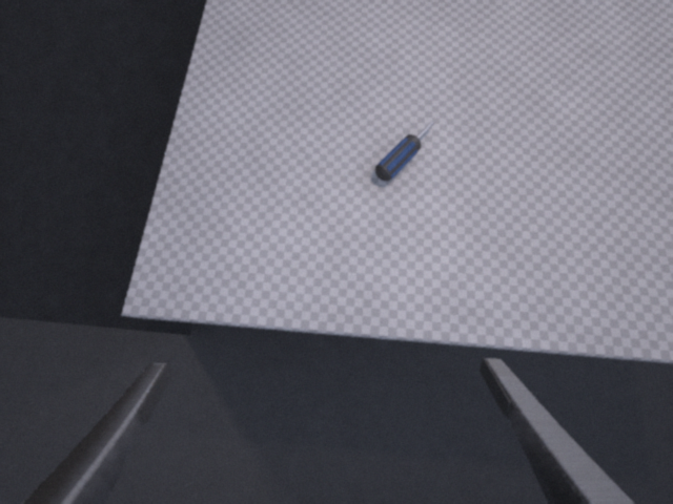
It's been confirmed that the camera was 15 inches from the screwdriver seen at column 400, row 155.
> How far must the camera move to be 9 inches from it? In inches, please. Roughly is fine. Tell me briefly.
That would be 6 inches.
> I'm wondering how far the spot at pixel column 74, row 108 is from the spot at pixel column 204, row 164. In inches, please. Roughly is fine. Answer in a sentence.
Measured in 3D, the distance from the spot at pixel column 204, row 164 to the spot at pixel column 74, row 108 is 16 inches.
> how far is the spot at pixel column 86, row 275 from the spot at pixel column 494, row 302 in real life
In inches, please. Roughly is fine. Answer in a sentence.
The segment joining the spot at pixel column 494, row 302 and the spot at pixel column 86, row 275 has a length of 29 inches.
